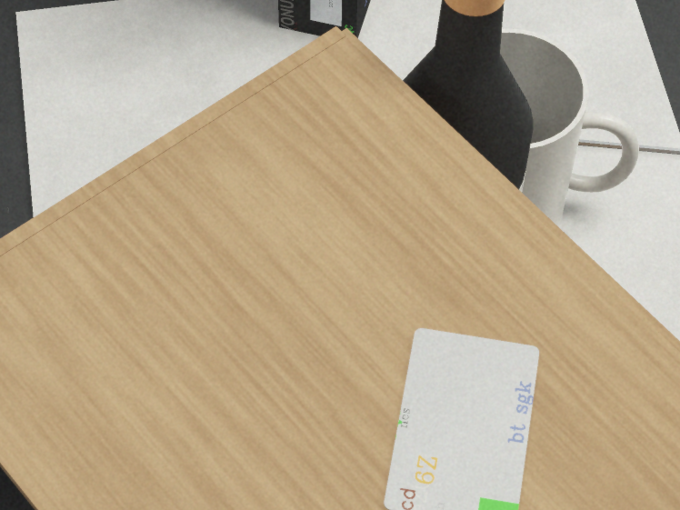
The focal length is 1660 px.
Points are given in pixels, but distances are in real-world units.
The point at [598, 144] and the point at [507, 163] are 9.9 in apart.
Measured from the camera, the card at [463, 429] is 27 in away.
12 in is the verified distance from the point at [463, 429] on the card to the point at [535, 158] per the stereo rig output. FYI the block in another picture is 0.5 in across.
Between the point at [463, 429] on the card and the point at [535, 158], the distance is 12 in.
